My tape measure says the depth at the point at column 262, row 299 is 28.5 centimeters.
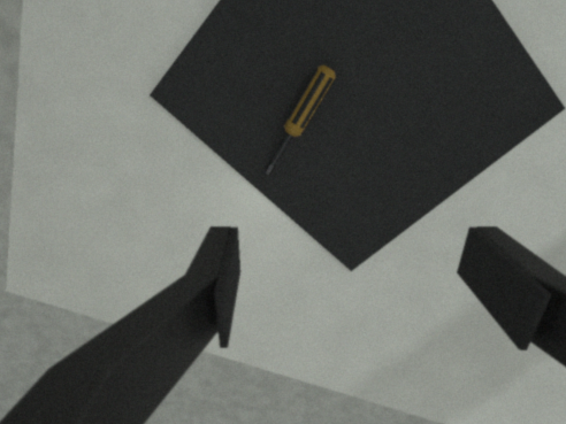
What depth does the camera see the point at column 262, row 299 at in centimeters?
28.5 centimeters

